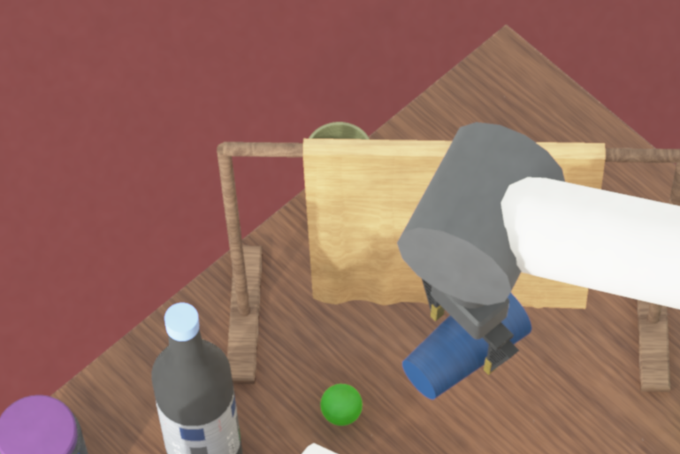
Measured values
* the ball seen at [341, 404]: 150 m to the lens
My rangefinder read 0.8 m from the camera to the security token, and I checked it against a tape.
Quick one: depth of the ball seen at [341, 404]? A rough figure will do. I think there's been a mix-up: it looks like 2.4 m, not 150 m.
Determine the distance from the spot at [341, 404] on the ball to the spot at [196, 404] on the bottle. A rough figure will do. Approximately 0.2 m
